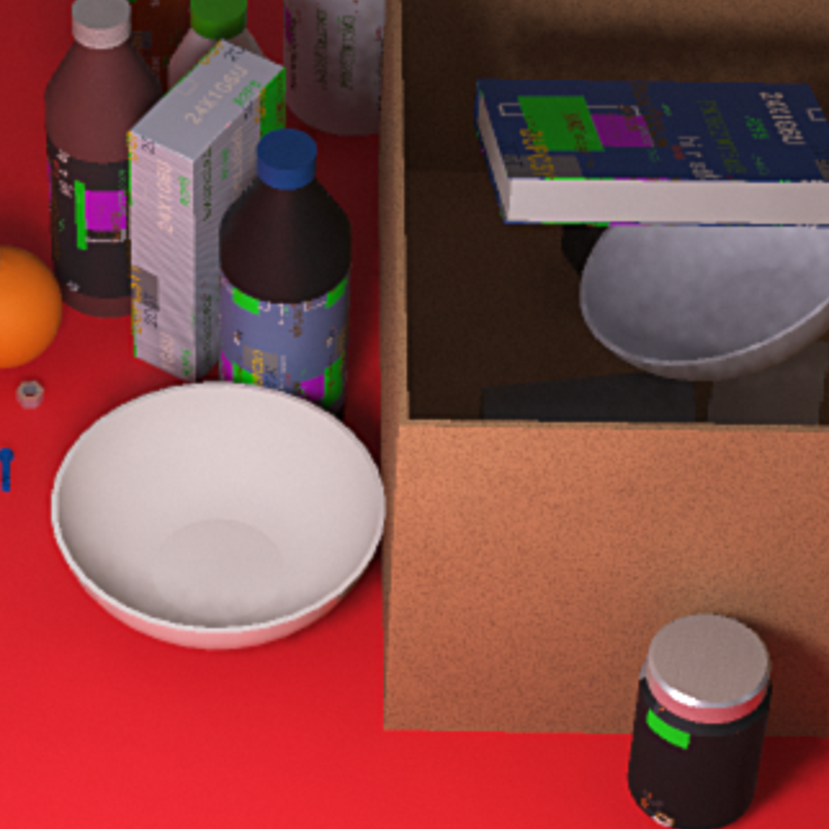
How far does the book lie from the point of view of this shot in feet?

Looks like 6.1 feet.

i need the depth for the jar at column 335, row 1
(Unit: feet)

I'd say 6.7 feet.

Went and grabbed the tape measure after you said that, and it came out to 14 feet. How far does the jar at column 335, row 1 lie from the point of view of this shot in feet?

No need to estimate: it's 14 feet.

